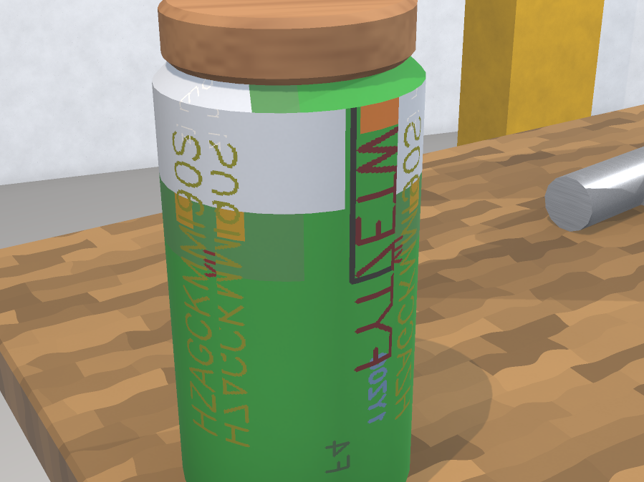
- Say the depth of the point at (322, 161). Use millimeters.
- 218 mm
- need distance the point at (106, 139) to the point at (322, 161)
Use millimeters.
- 2601 mm
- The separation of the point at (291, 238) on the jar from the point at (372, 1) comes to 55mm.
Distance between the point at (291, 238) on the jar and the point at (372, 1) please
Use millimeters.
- 55 mm
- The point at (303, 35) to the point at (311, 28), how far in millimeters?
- 2 mm
